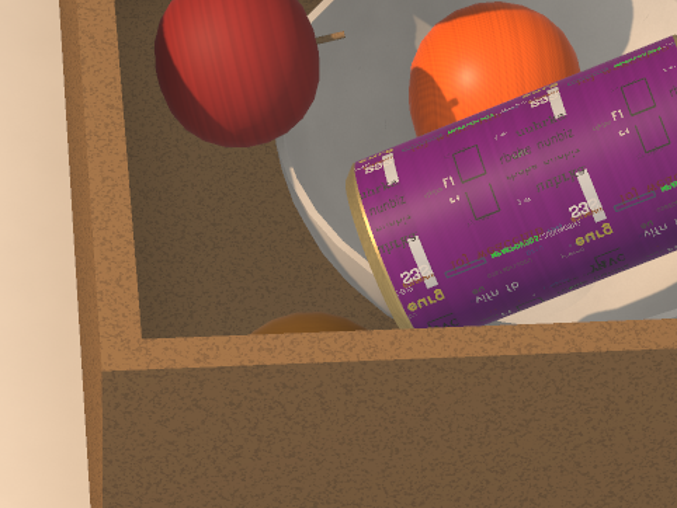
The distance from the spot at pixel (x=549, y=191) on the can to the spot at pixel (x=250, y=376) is 12 cm.
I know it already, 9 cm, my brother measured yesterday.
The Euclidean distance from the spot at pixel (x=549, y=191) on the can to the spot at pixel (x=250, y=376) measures 9 cm.
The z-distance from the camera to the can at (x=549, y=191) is 75 cm.
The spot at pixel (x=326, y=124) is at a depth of 87 cm.
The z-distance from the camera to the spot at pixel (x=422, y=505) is 74 cm.
